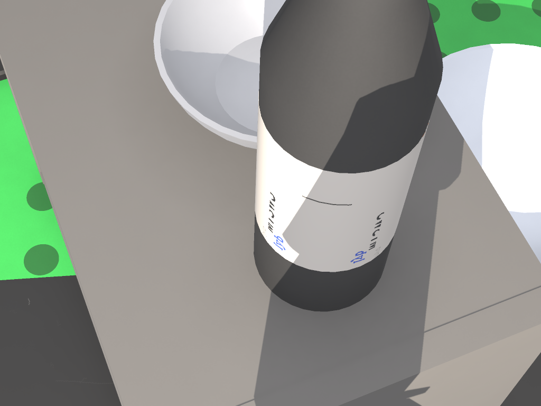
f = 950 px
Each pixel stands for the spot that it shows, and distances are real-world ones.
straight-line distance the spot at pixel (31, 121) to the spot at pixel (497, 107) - 36.6 cm
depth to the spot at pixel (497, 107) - 69.4 cm
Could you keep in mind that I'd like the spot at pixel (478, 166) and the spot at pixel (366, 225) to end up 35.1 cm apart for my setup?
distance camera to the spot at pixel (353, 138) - 29.9 cm
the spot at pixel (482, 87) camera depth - 69.1 cm
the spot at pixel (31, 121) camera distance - 46.2 cm
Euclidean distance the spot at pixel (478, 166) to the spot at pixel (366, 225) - 12.5 cm
